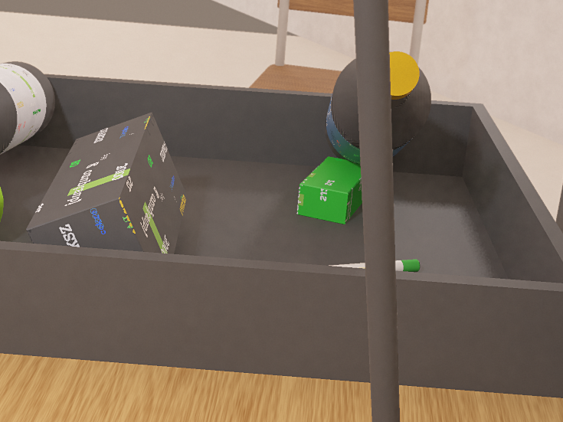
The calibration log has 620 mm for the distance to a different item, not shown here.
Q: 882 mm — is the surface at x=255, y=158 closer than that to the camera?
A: no
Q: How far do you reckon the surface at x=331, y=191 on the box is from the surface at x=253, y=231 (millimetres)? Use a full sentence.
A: Taking depth into account, the surface at x=331, y=191 on the box and the surface at x=253, y=231 are 77 mm apart.
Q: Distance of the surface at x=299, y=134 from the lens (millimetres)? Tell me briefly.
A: The surface at x=299, y=134 sits 1029 mm from the camera.
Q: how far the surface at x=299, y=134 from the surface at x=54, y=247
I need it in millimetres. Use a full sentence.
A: The 3D distance between the surface at x=299, y=134 and the surface at x=54, y=247 comes to 417 mm.
